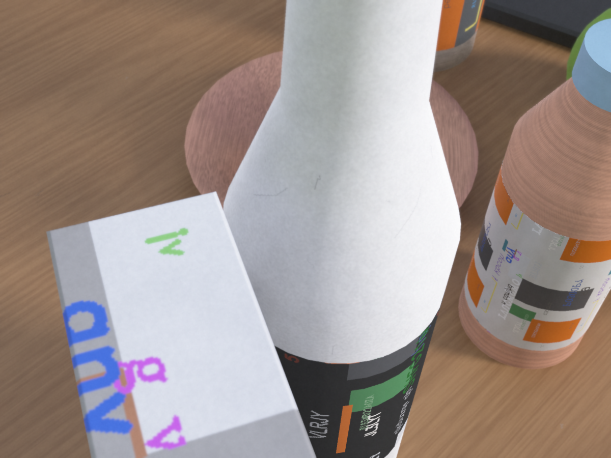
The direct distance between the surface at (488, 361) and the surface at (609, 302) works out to 6.6cm.
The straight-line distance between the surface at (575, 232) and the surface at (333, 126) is 13.7cm.
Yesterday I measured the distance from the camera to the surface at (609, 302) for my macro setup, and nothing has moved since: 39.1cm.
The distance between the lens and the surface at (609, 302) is 39.1cm.
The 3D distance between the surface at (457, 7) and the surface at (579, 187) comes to 20.9cm.
